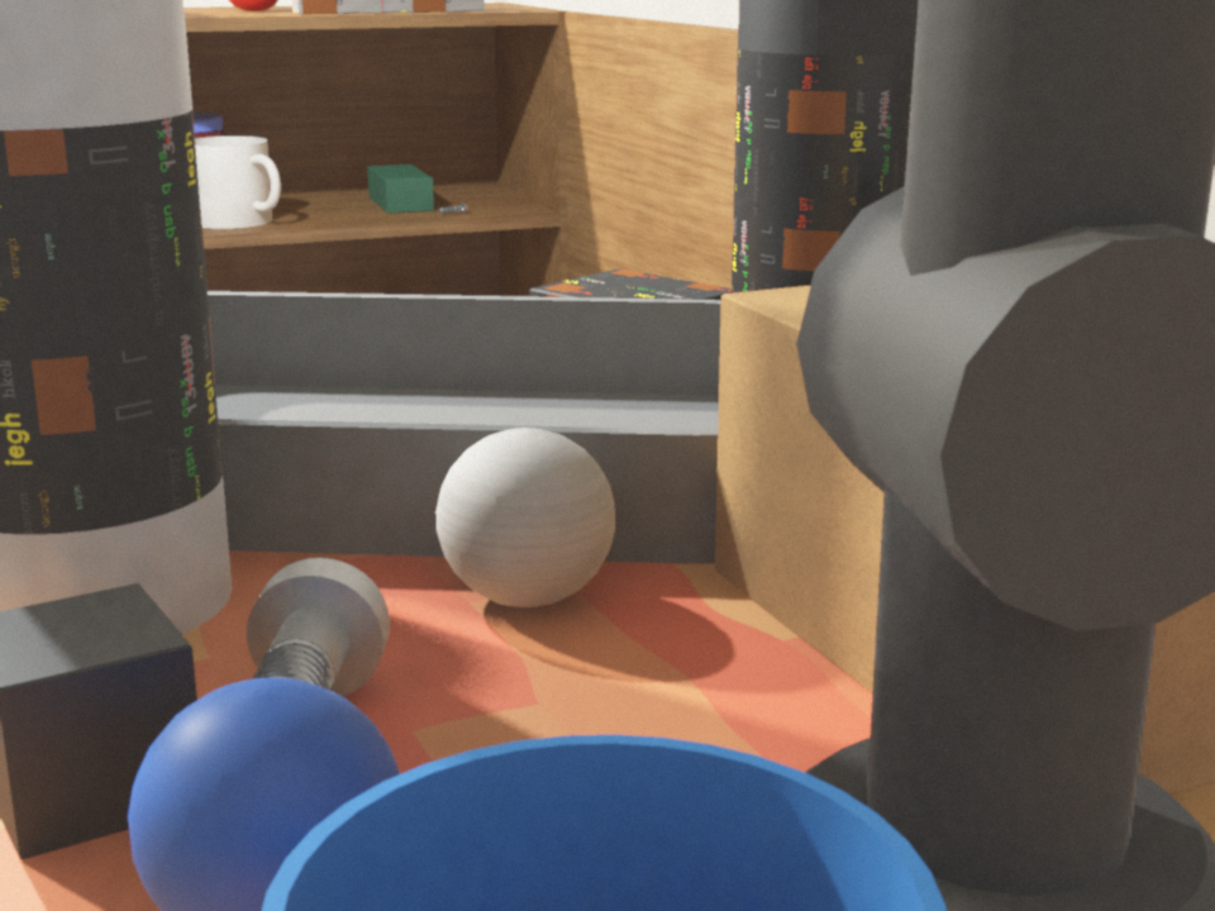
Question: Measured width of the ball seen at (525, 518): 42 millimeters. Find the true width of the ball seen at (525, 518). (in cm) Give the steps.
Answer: Actual size ≈ 4.2 cm (your figure)
No estimate is needed, so the answer is 4.2 cm.
